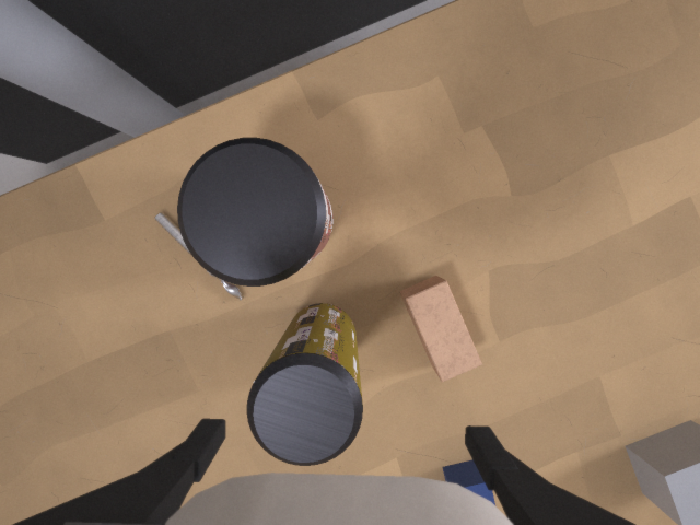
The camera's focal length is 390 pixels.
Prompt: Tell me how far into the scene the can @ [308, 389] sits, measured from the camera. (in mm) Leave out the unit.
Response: 174

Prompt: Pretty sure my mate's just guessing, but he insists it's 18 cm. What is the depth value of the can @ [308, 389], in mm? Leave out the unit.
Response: 174

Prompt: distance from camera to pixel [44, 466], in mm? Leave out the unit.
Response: 314

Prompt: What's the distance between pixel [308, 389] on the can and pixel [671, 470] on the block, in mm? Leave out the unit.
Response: 284

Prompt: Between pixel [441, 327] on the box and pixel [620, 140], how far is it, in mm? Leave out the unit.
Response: 200

